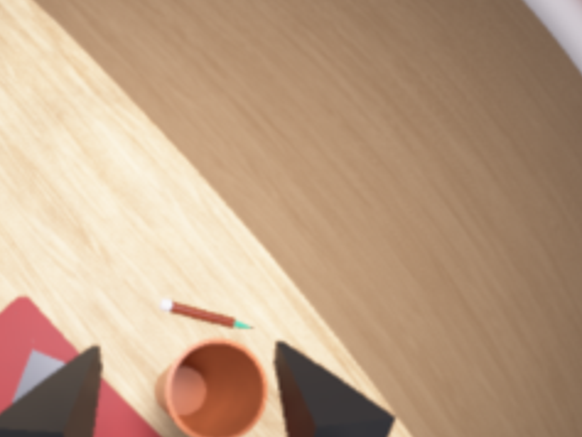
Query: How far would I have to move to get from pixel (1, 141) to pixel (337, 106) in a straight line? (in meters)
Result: Roughly 1.302 m in a straight line.
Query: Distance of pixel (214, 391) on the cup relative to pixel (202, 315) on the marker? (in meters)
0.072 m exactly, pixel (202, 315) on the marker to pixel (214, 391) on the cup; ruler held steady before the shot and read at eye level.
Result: From what you told me, 0.072 m.
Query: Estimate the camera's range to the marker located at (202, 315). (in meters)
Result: The depth is 0.386 m.
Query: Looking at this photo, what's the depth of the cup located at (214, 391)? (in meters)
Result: 0.35 m from the camera.
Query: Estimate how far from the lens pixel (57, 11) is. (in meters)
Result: The depth is 1.215 m.
